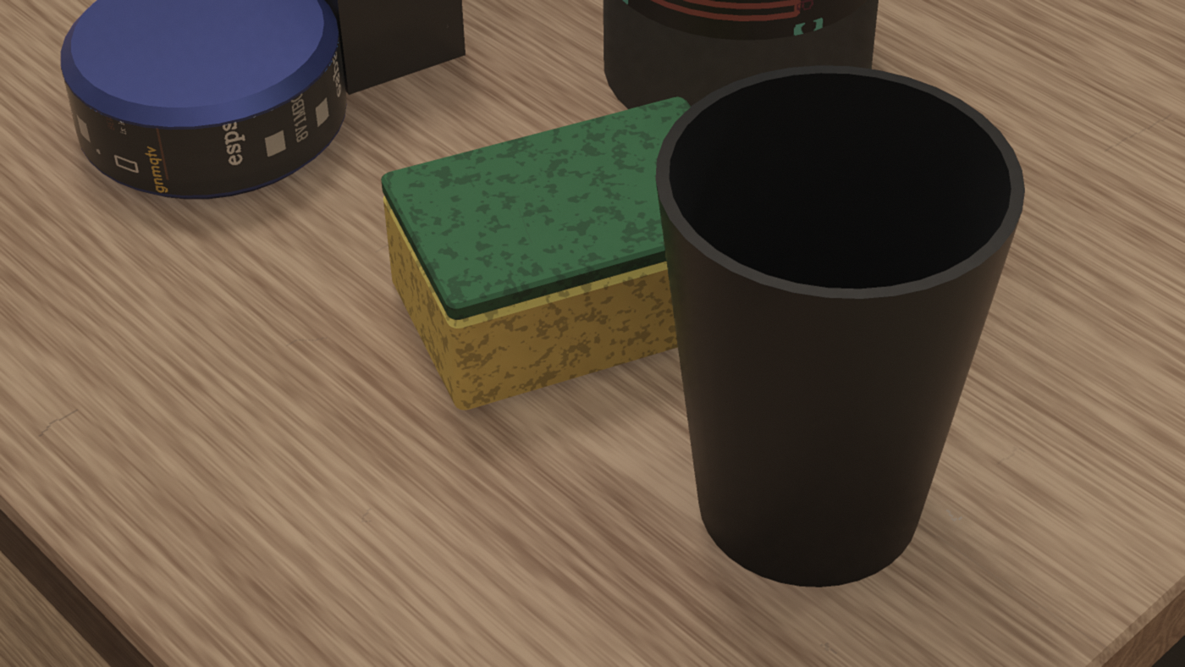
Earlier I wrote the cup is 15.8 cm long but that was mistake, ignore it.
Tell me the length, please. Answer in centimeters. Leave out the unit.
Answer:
12.5
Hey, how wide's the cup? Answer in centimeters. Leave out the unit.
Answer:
7.3
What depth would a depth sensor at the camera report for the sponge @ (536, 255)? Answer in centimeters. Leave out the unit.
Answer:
53.1
